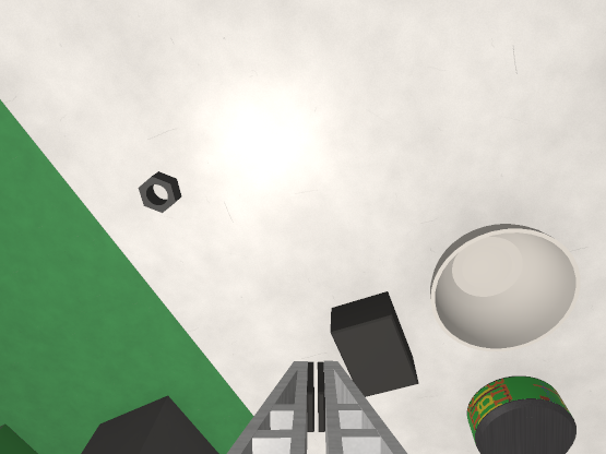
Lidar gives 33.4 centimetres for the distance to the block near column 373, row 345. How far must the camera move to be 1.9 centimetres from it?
31.5 centimetres

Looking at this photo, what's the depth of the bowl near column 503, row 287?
33.9 centimetres

